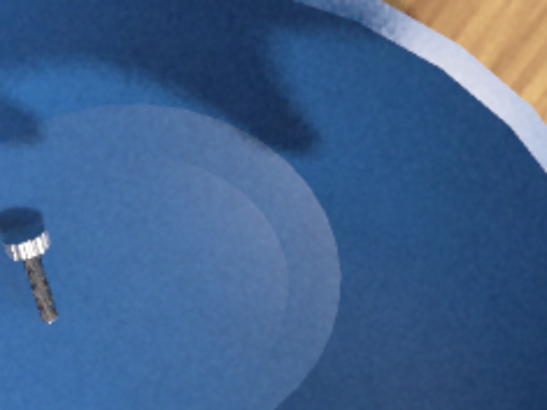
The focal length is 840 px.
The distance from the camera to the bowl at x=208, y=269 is 14.1 cm.
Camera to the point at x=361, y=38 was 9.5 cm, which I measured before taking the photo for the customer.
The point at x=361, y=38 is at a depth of 9.5 cm.
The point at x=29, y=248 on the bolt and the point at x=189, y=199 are 2.6 cm apart.
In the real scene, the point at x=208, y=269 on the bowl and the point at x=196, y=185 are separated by 1.6 cm, point to point.
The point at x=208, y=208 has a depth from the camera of 13.5 cm.
